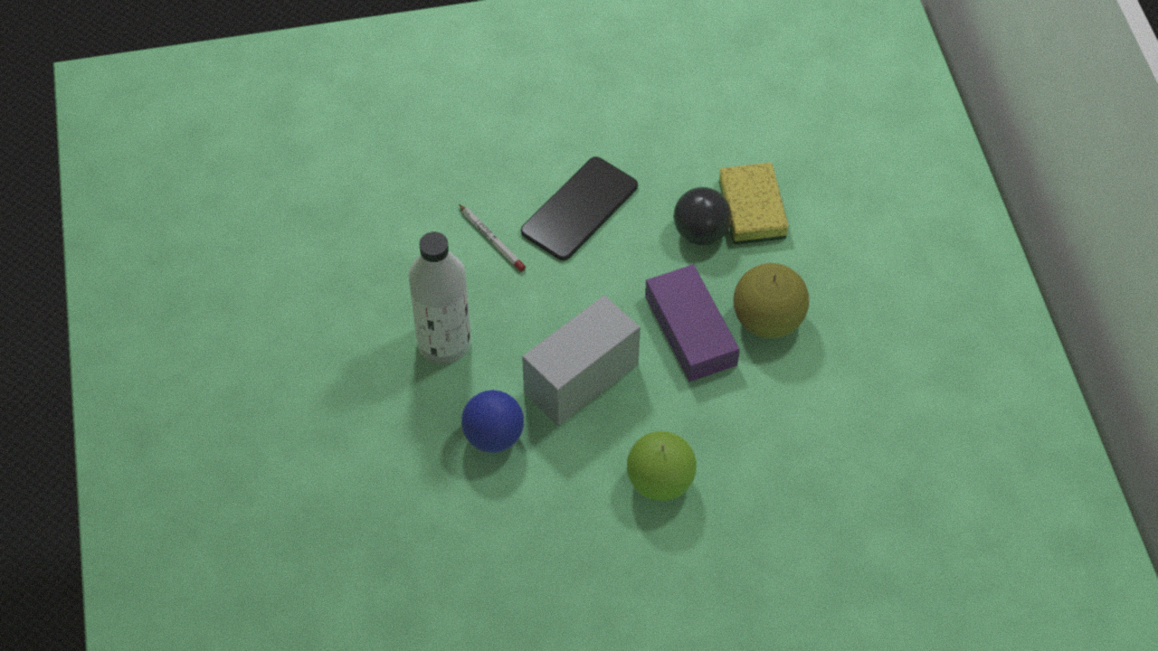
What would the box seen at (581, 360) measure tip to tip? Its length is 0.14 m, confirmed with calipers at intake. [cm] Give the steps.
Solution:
Real size ≈ 14.0 cm (given)
No estimate is needed, so the answer is 14.0 cm.
